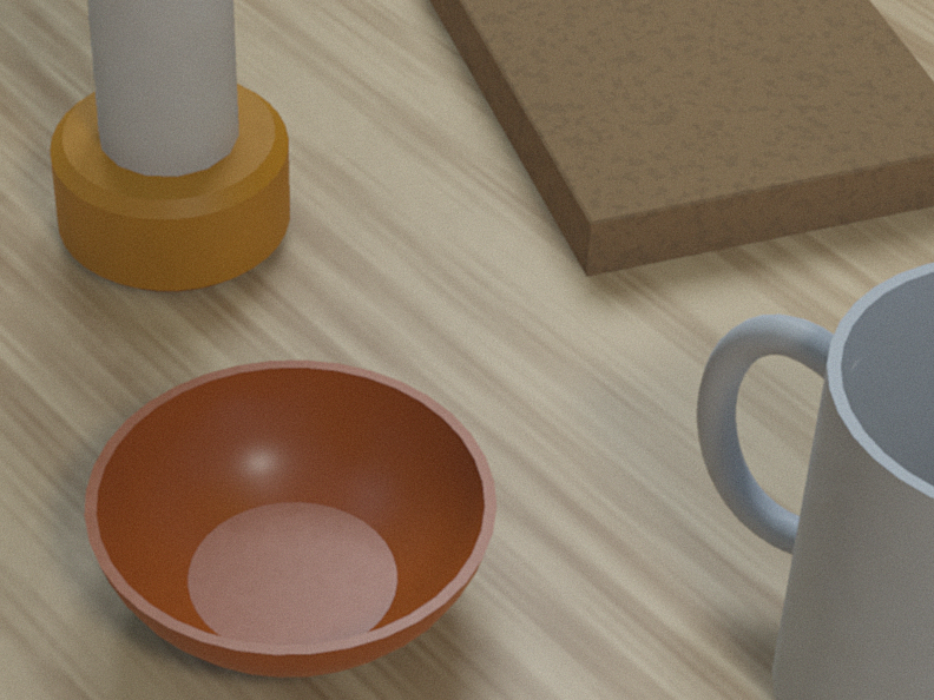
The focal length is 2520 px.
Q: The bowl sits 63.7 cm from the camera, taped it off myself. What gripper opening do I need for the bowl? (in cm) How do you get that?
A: Distance from the camera = 63.7 cm, as given
Edge pixels: (85, 518), (494, 518)
Size in the image = 494 − 85 = 409 px
Physical size = distance from the camera × size in the image / focal length = 63.7 × 409 / 2520 = 10.3 cm
